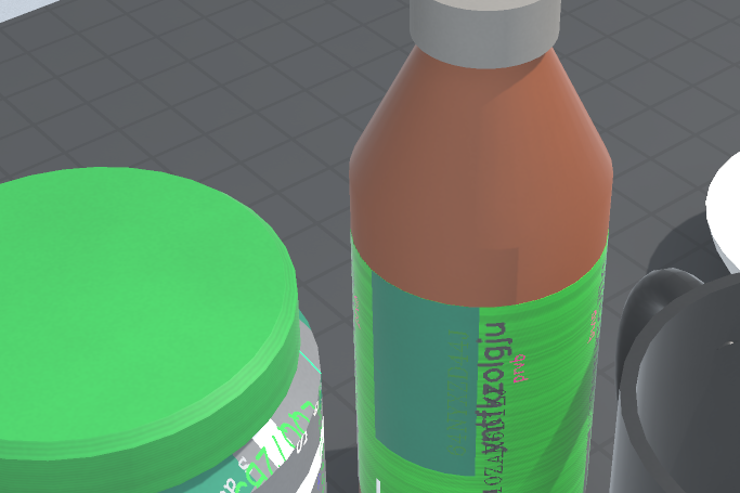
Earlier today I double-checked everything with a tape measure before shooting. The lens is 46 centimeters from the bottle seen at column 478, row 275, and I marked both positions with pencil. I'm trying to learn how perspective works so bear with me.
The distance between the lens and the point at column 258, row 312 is 37 centimeters.
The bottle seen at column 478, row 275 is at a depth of 46 centimeters.
